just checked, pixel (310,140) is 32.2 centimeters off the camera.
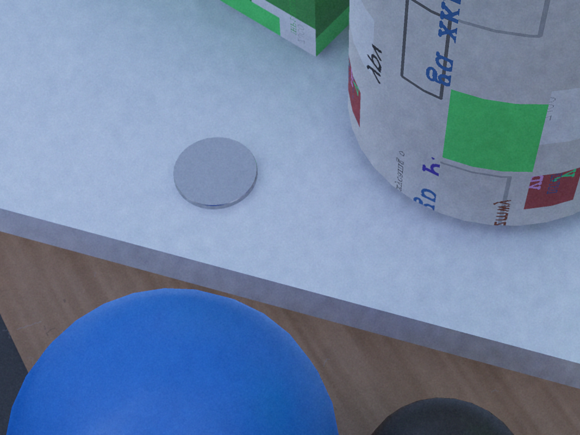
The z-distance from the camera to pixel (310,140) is 32.2 centimeters.
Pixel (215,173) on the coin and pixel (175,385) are 10.2 centimeters apart.
